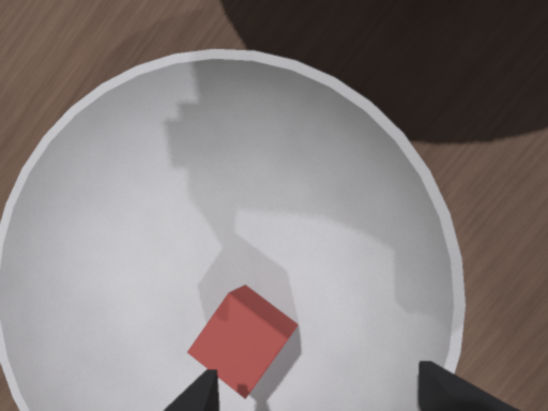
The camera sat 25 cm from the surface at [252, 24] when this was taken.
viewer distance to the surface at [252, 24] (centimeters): 25
